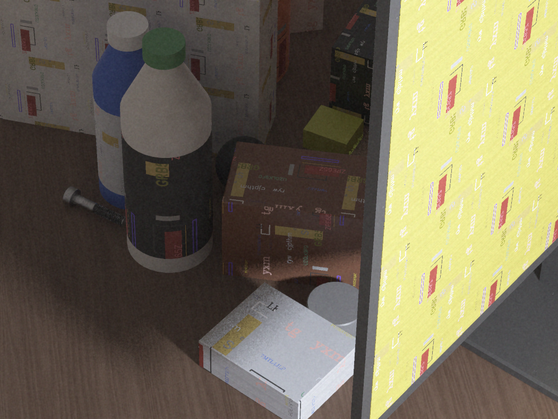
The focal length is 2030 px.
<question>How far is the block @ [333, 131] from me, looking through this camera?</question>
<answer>160 cm</answer>
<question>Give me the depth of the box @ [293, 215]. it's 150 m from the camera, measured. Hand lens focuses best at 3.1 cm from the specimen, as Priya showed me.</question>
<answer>That 150 m doesn't fit this picture. I'd estimate 145.9 cm.</answer>
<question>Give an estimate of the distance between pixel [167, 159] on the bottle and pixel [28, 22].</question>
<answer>19.6 cm</answer>
